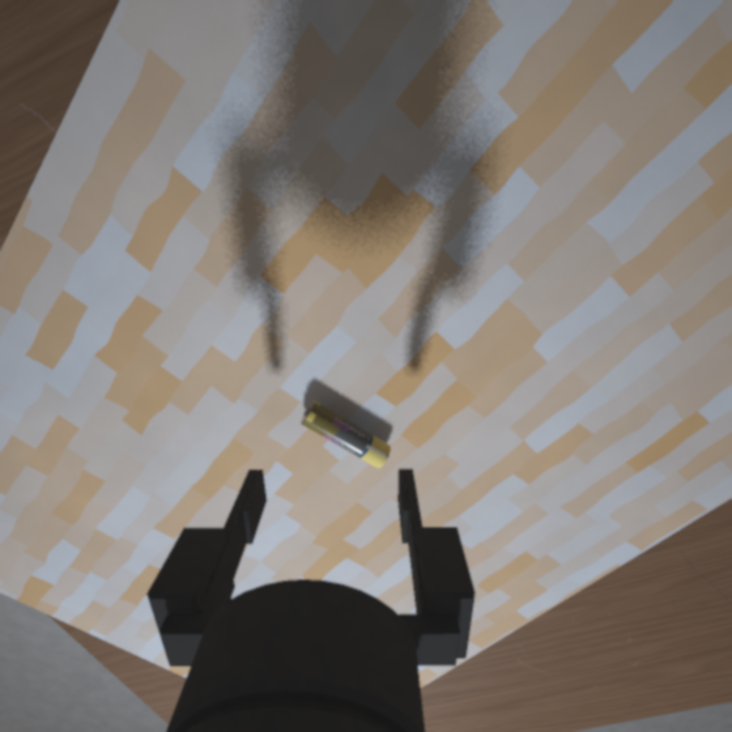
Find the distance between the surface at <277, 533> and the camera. About 25.5 cm
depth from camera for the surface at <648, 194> About 17.1 cm
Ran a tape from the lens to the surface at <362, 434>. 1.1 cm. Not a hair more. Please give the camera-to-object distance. About 21.2 cm, going by the photo. Is 1.1 cm a typo?
